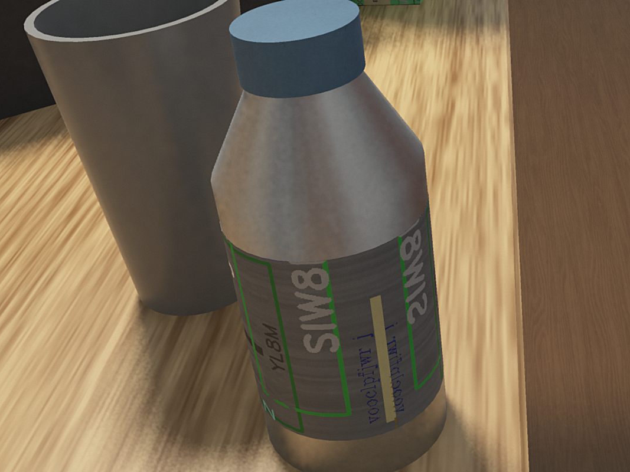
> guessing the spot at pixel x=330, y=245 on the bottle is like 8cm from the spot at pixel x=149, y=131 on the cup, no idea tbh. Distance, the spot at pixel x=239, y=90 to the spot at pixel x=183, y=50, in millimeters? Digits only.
31
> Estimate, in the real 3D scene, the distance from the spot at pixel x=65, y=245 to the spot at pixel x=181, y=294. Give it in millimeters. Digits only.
86
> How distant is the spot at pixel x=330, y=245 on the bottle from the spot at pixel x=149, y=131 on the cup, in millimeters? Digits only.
96
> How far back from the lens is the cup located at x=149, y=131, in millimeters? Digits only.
280
